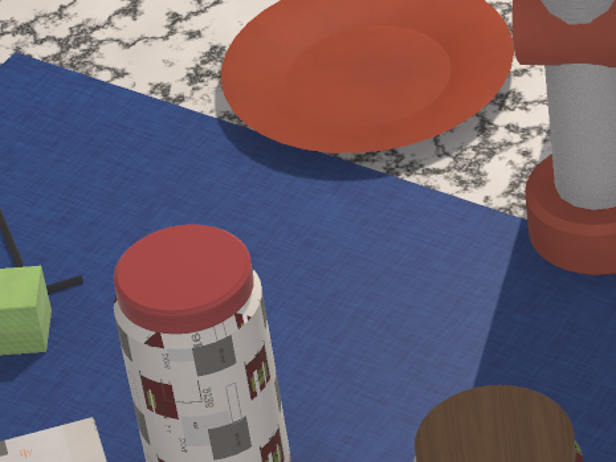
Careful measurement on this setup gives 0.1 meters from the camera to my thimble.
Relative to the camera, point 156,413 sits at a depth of 1.43 meters.
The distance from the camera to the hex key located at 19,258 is 1.65 meters.
